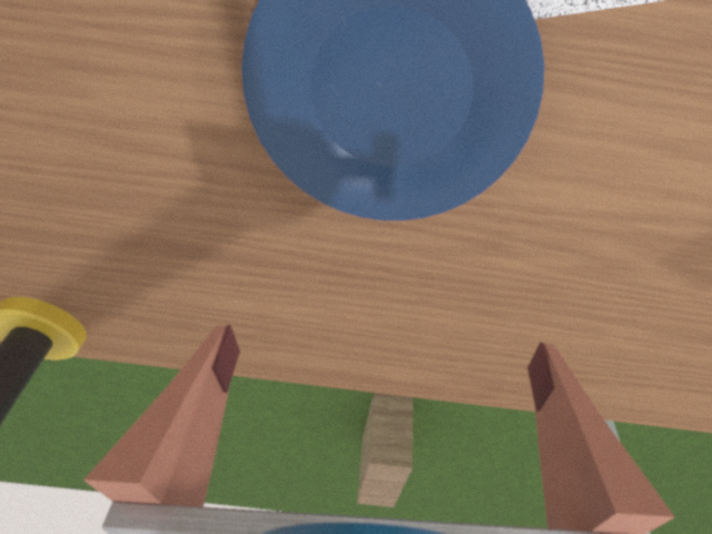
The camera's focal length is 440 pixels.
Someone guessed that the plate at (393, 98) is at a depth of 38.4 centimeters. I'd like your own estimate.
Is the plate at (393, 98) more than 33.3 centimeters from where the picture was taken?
No.

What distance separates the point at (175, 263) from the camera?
About 42.5 centimeters.

